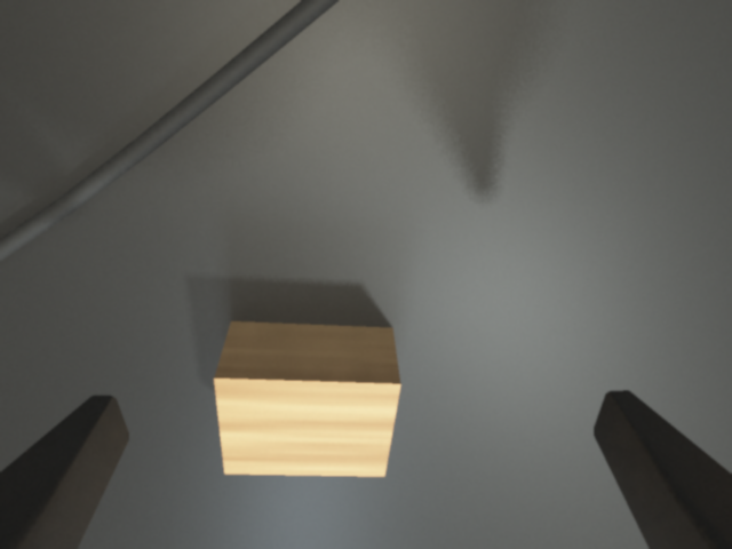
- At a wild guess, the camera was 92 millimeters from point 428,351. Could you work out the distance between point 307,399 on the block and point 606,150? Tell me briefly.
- My estimate is 91 millimeters.
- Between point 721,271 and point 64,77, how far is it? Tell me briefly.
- Just about 163 millimeters.
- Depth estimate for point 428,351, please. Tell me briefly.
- I'd estimate 143 millimeters.
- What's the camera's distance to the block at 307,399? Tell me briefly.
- I'd estimate 121 millimeters.
